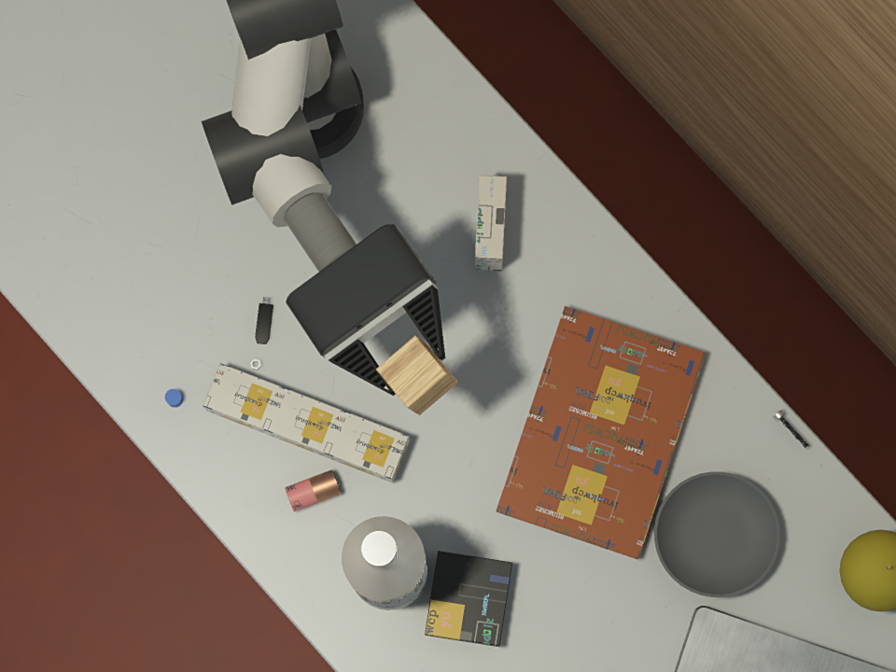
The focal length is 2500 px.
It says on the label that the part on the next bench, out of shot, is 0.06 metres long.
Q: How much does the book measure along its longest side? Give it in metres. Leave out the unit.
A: 0.21
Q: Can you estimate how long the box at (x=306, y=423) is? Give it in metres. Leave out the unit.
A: 0.2
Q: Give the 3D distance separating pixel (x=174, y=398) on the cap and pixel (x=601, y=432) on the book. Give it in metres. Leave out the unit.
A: 0.42
